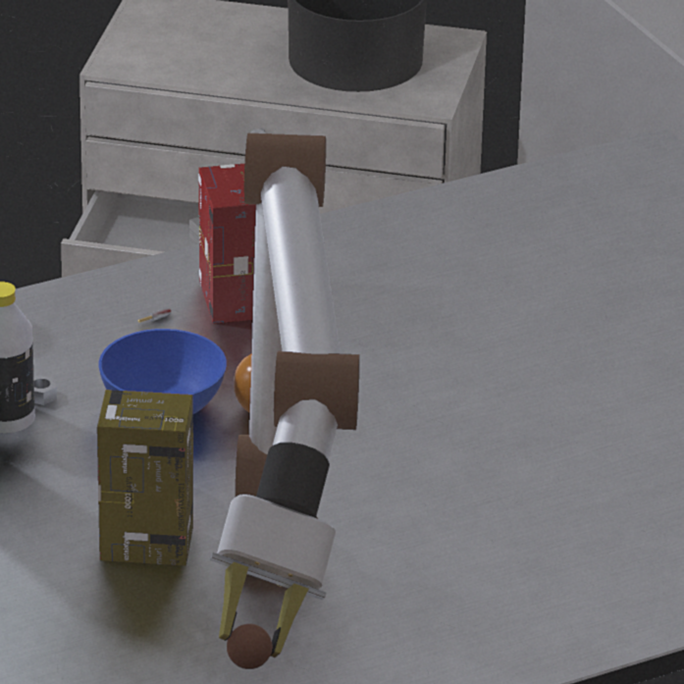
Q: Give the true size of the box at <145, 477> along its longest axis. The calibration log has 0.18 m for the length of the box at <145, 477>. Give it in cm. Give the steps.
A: True size ≈ 18.0 cm (given)
So the length is 18.0 cm.
